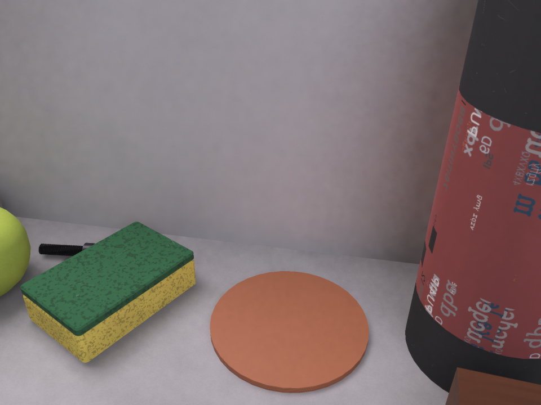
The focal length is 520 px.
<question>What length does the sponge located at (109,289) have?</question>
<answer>93 mm</answer>
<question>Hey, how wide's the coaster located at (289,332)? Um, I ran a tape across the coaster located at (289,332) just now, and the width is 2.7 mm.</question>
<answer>About 95 mm, going by the photo. Is 2.7 mm a typo?</answer>
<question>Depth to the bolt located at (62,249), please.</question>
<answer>366 mm</answer>
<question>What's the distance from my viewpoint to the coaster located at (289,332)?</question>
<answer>310 mm</answer>
